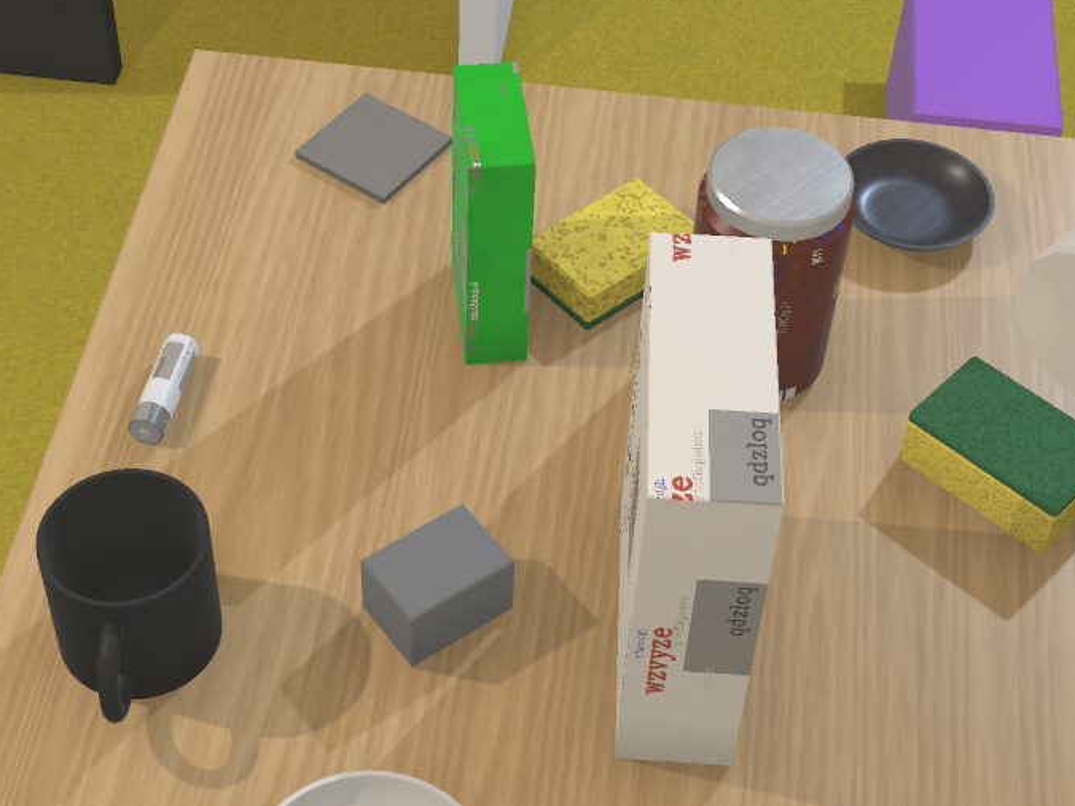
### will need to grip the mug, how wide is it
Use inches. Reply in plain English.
3.2 inches

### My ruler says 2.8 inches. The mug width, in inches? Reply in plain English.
From what you told me, 2.8 inches.

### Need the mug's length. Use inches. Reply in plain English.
4 inches end to end.

